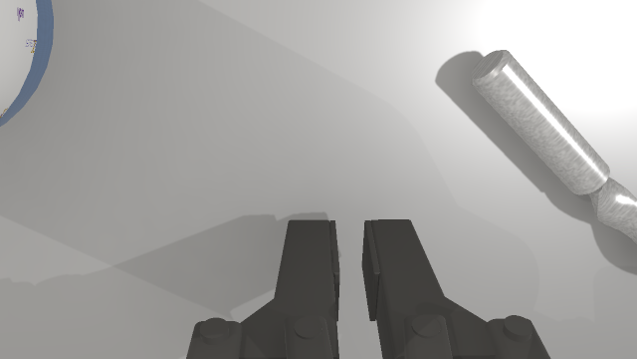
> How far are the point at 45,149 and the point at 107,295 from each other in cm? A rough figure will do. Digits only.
4
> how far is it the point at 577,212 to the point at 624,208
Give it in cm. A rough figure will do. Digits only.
1
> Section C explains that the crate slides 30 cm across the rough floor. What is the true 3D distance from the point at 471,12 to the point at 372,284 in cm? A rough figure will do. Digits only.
7
